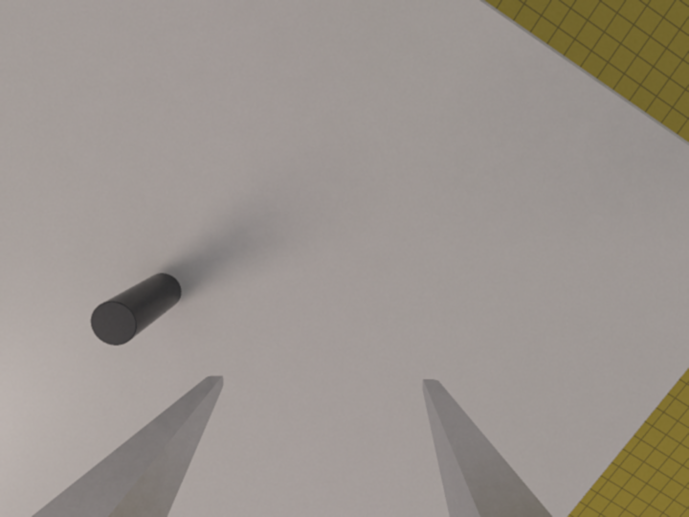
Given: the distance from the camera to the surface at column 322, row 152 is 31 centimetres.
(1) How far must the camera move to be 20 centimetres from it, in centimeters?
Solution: 11 centimetres.
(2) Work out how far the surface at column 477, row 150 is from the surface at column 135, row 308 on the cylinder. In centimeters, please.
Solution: 23 centimetres.
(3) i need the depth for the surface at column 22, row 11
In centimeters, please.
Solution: 30 centimetres.
